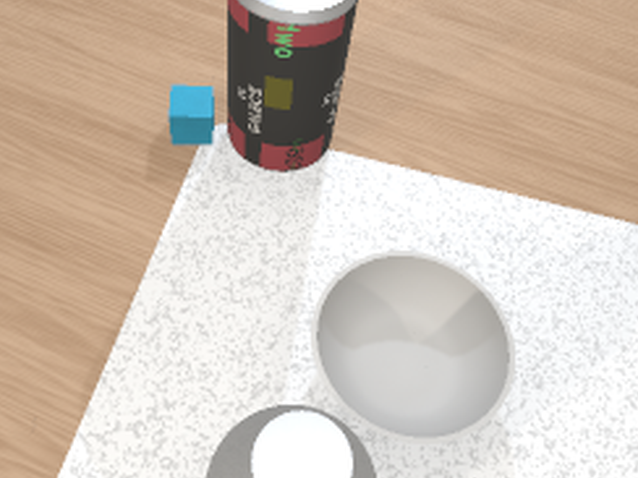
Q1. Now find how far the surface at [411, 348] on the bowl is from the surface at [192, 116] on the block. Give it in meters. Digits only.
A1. 0.19

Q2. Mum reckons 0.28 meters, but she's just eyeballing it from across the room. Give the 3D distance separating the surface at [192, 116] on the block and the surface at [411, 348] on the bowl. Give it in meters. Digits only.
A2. 0.19

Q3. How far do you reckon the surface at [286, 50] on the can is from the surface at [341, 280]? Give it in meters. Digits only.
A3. 0.12

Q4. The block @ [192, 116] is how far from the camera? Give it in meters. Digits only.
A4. 0.4

